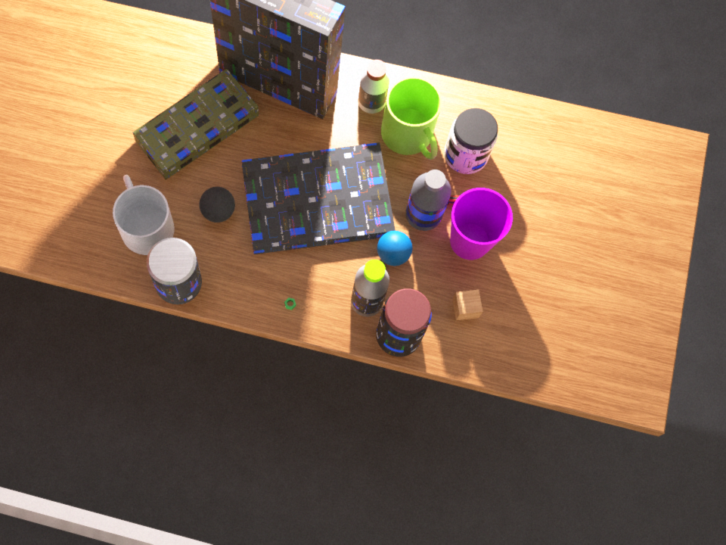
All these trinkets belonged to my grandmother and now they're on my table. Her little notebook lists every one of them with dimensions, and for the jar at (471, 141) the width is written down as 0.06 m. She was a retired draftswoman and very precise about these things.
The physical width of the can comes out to 0.06 m.
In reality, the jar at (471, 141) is 0.06 m wide.
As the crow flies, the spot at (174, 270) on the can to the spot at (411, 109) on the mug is 0.43 m.
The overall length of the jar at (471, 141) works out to 0.1 m.
